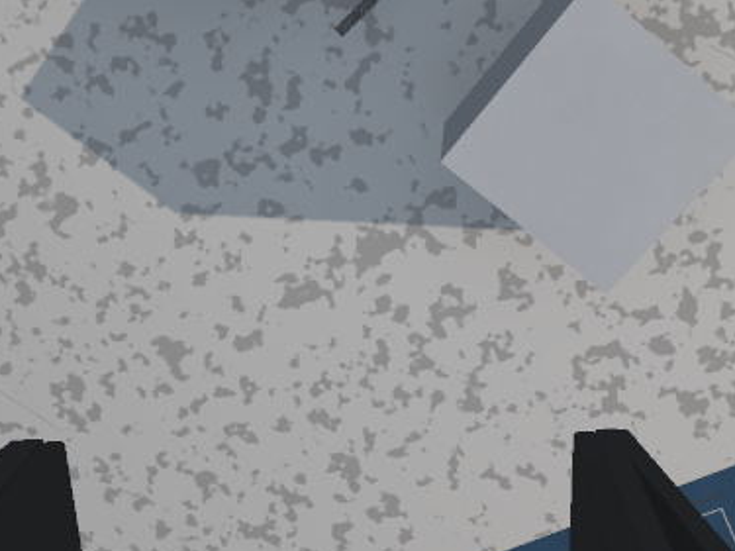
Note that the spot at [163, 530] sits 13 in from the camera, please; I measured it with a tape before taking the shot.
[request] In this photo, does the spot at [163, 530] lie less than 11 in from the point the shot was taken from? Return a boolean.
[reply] false
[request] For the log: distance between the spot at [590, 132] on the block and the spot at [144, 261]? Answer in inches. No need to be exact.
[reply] 6
